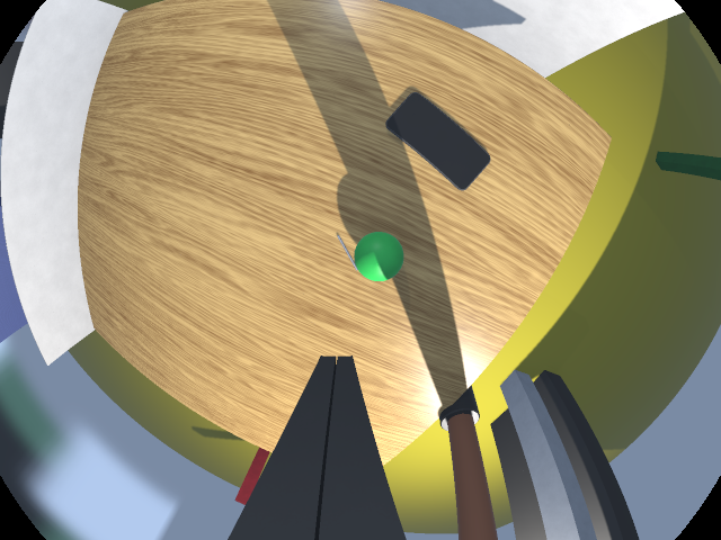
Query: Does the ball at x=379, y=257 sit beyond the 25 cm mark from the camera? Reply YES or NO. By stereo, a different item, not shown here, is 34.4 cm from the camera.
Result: YES.
